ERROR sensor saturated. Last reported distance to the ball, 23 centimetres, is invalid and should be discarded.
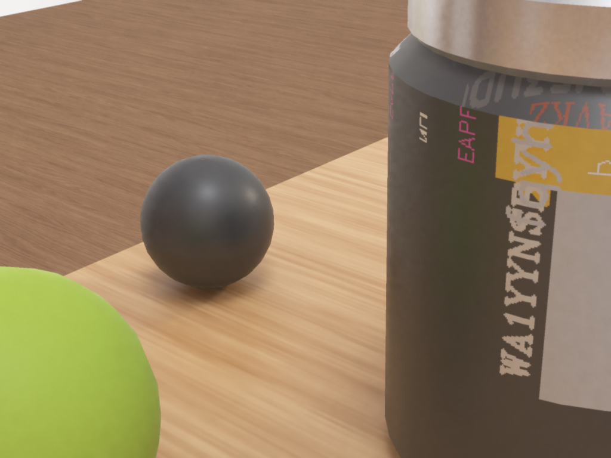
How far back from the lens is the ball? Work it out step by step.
Physical size: about 3.9 cm
Edge pixels: (140, 221), (273, 221)
Size in the image = 273 - 140 = 133 px
Focal length: about 970 px
Distance from the camera = focal length * physical size / size in the image = 970 * 3.9 / 133 = 28.4 cm
